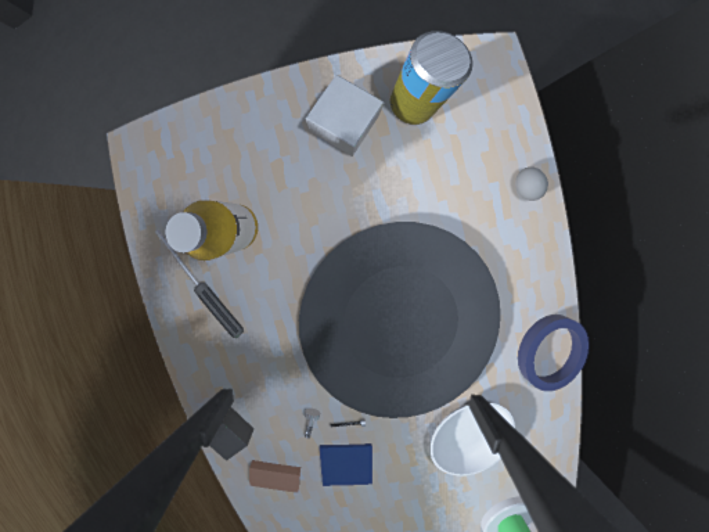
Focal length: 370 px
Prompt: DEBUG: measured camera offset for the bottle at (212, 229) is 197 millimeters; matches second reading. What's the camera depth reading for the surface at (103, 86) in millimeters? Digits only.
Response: 789

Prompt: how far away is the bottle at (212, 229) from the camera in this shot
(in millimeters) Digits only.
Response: 197

